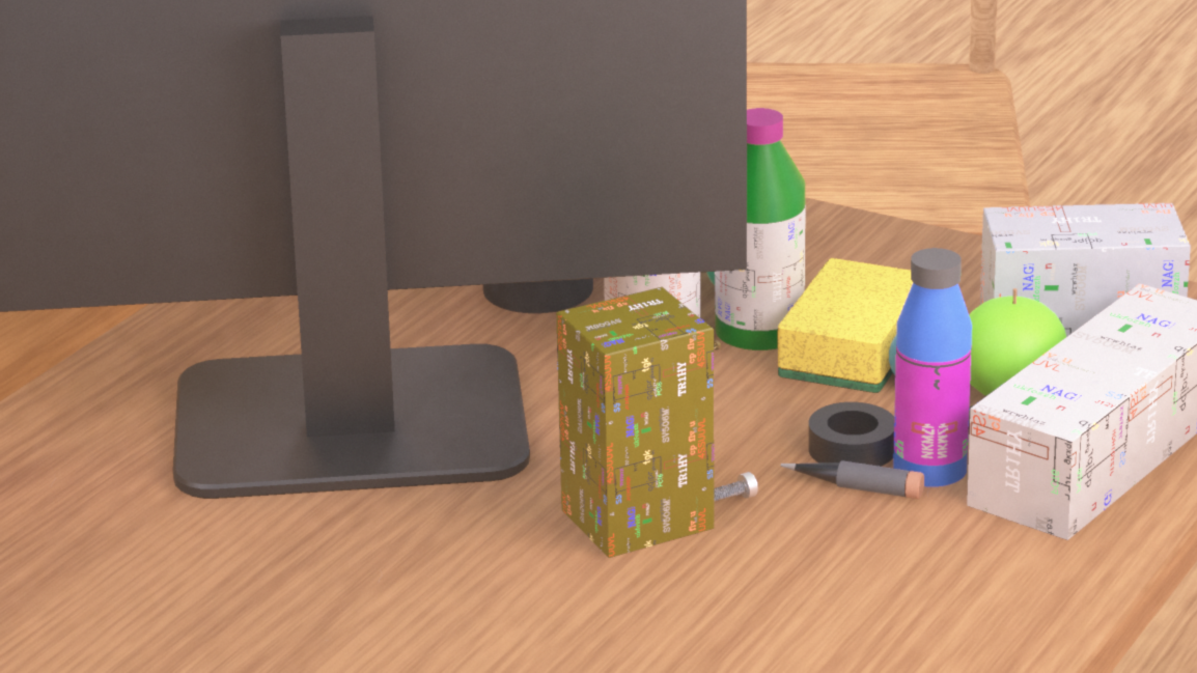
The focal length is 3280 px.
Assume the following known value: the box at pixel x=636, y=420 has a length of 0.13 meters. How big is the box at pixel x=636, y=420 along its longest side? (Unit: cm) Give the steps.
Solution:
Physical span = 13.0 cm (from the question)
There's nothing to calculate: the length is 13.0 cm.
